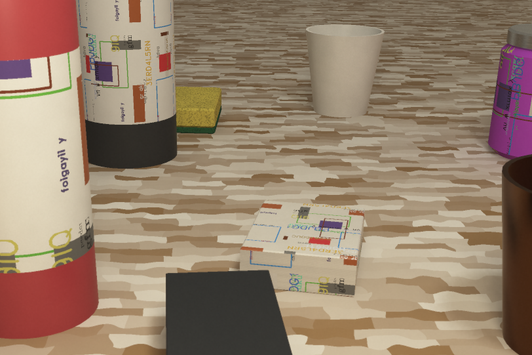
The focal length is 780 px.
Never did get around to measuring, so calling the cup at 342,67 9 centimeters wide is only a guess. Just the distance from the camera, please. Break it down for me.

Actual size ≈ 7.1 cm
Edge pixels: (310, 70), (375, 70)
Size in pixels = 375 − 310 = 65 px
Depth = focal length × actual size ÷ size in pixels = 780 × 7.1 ÷ 65 = 85.2 cm
